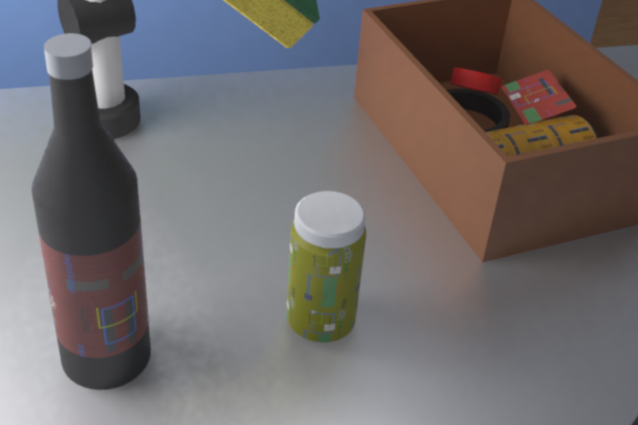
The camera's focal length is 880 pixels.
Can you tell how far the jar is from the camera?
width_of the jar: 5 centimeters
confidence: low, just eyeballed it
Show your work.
True span ≈ 6.0 cm
Endpoints: (288, 264), (362, 269)
Span in the image = sqrt((362 - 288)^2 + (269 - 264)^2) = 74 px
Distance = focal length * true span / span in the image = 880 * 6.0 / 74 = 71.4 cm
